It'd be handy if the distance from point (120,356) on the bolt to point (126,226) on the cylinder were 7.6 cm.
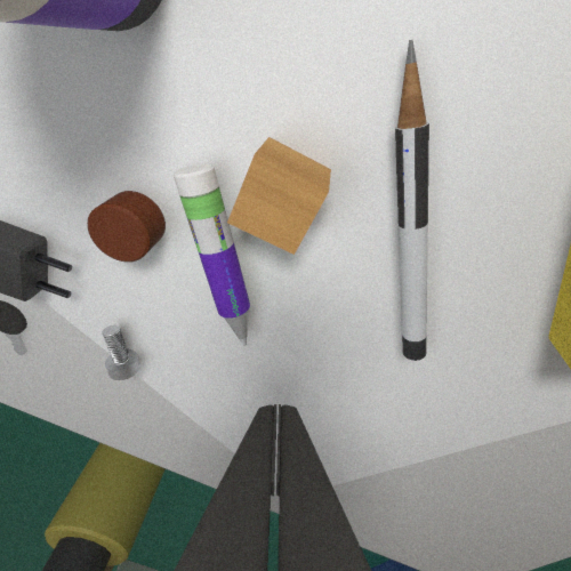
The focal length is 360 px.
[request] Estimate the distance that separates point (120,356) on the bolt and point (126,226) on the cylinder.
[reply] 9.7 cm
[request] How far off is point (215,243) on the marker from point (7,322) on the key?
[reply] 16.7 cm
